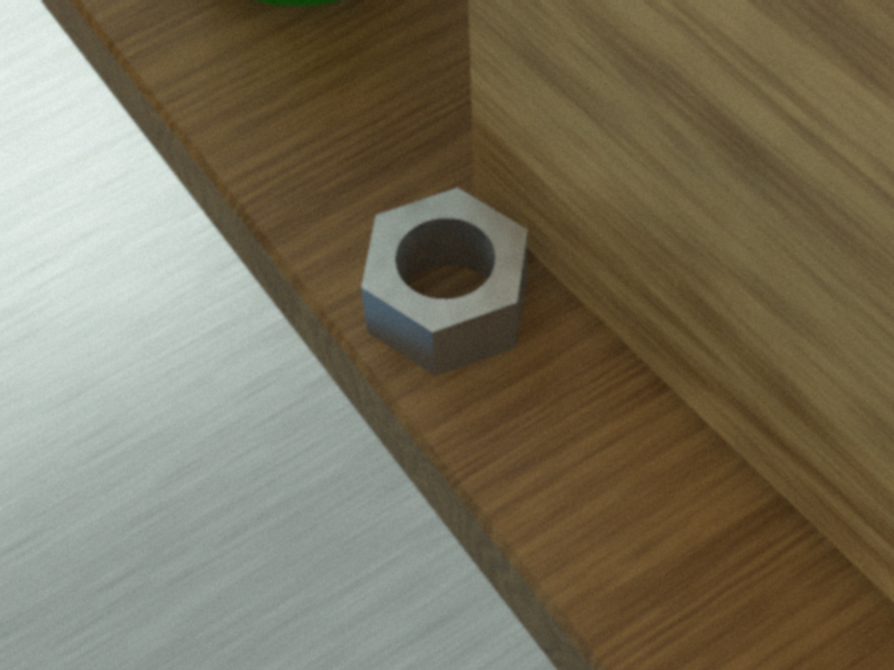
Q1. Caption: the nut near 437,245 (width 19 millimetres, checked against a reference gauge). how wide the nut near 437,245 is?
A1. 19 millimetres.

